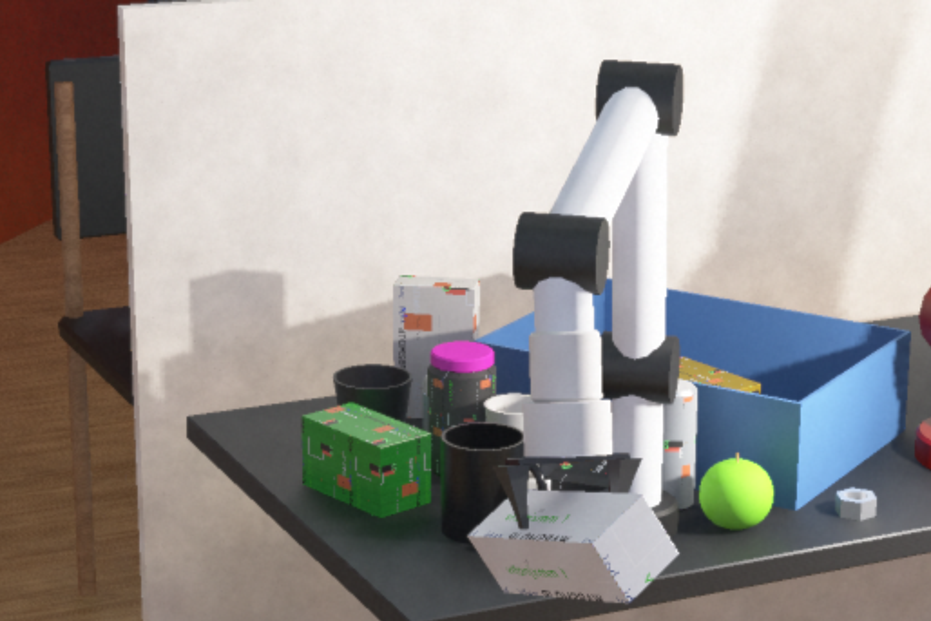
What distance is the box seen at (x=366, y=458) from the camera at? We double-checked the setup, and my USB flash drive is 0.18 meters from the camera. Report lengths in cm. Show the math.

True size ≈ 10.1 cm
Endpoints: (348, 504), (383, 415)
Size in pixels = √((383 - 348)² + (504 - 415)²) = 96 px
Focal length ≈ 2670 px
Distance from the camera = focal length · true size / size in pixels = 2670 · 10.1 / 96 = 280.9 cm
